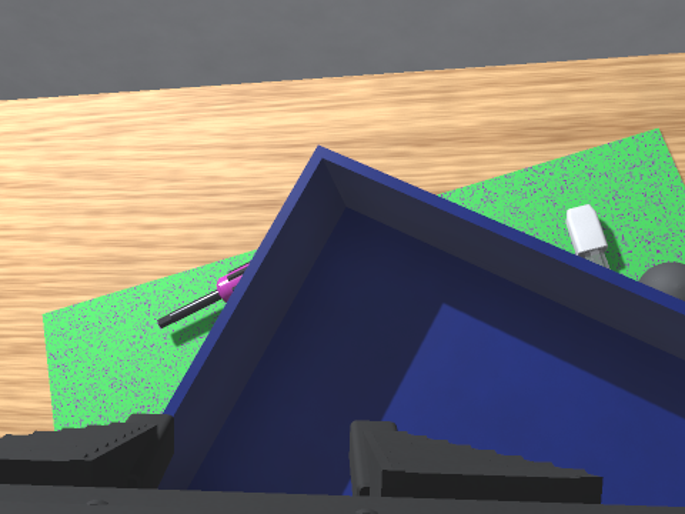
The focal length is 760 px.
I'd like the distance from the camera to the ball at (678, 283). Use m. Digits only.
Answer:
0.441
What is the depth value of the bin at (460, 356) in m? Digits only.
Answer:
0.487
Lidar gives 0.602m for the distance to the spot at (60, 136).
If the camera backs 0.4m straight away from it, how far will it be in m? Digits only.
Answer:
1.002
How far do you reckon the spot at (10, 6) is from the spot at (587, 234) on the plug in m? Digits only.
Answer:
0.748
